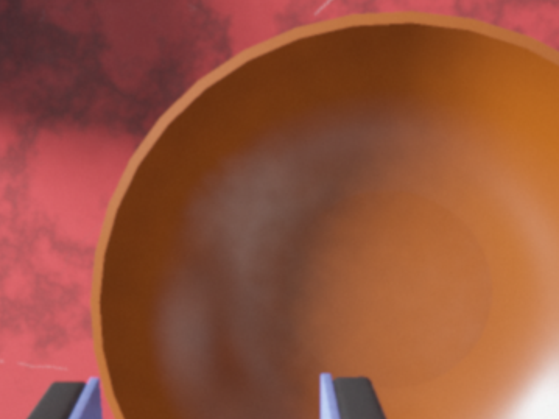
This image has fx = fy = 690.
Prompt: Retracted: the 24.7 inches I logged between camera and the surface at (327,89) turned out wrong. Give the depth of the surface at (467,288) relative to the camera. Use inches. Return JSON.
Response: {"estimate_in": 9.7}

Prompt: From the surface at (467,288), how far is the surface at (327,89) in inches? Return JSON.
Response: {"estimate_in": 3.4}

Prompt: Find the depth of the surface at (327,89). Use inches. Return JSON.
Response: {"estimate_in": 8.9}

